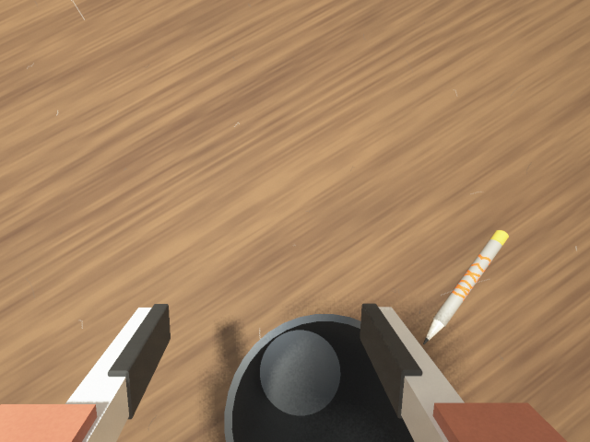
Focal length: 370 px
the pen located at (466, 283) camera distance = 24.8 cm
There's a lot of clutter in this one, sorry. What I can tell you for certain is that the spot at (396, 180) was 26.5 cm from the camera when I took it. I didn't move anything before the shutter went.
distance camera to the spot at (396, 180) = 26.5 cm
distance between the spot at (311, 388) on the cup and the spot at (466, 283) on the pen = 12.2 cm
